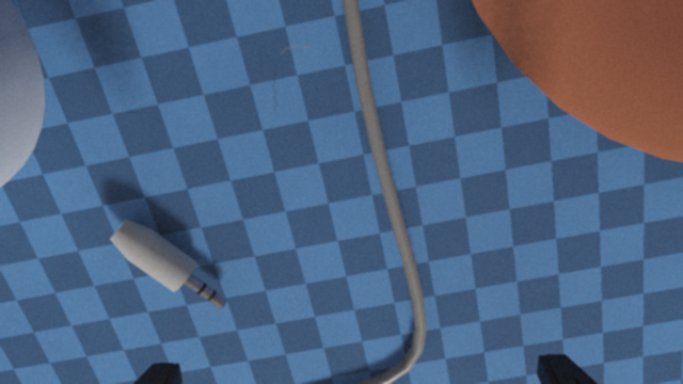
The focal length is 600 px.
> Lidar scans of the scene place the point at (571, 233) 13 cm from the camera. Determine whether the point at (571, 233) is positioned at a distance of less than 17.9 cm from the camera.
yep
